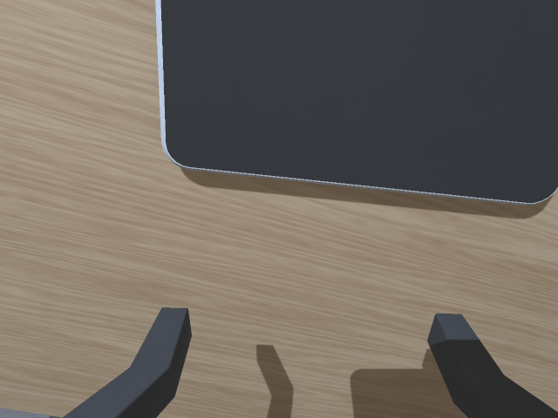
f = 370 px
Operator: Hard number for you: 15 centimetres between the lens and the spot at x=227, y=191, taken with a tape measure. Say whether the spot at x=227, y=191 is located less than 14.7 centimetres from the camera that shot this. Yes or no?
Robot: no
